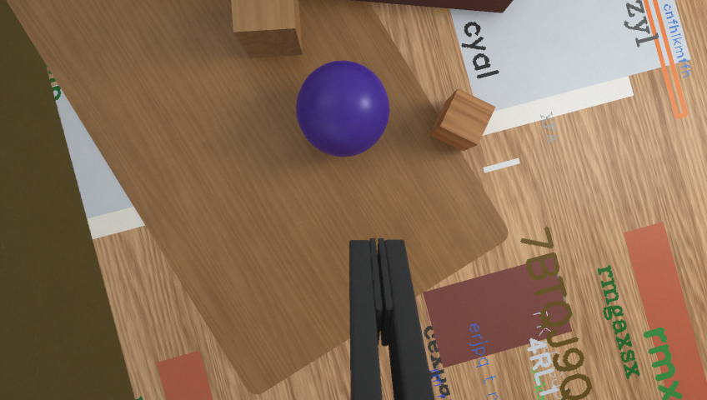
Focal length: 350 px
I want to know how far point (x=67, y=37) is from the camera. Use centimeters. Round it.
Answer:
28 cm, roughly.
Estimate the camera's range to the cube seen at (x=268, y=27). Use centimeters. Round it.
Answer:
24 cm from the camera.
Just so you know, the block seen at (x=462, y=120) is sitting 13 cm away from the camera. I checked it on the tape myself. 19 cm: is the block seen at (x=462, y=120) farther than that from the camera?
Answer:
nope
